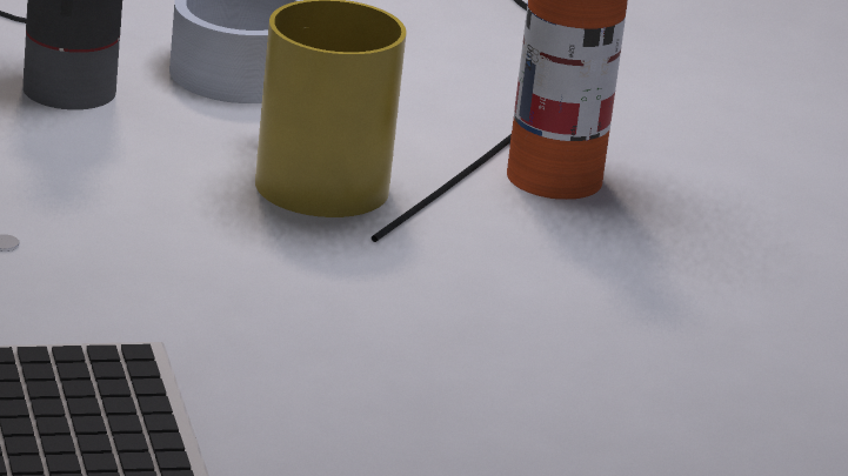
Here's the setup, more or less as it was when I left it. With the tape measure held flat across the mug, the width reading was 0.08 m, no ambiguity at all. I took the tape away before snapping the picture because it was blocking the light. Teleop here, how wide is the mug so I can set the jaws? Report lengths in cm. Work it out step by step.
True span ≈ 8.0 cm (your figure)
No estimate is needed, so the answer is 8.0 cm.
